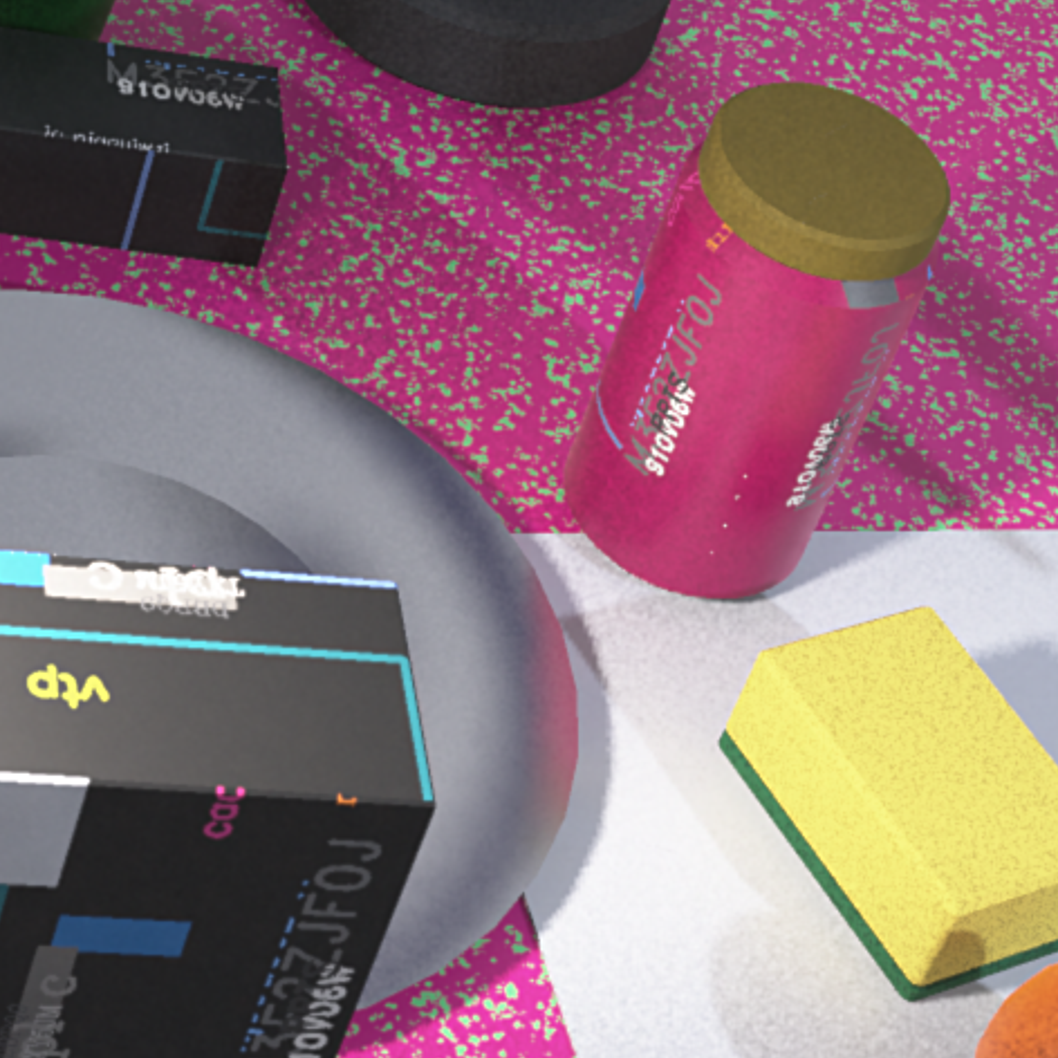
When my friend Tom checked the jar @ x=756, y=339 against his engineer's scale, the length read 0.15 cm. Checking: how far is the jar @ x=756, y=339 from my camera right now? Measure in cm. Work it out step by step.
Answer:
0.15 cm can't be right, so I'll go by the picture.
True span ≈ 14.9 cm
Opposite edges: (660, 588), (856, 97)
Span in pixels = sqrt((856 - 660)^2 + (588 - 97)^2) = 529 px
Focal length ≈ 3910 px
Depth = focal length * true span / span in pixels = 3910 * 14.9 / 529 = 110.1 cm
